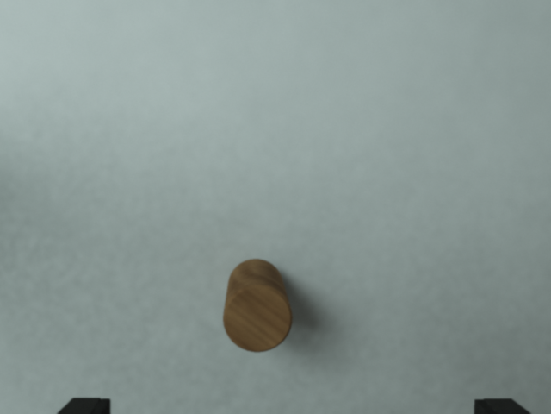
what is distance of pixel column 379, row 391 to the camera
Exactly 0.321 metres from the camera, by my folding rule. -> The camera is 0.321 metres from pixel column 379, row 391.
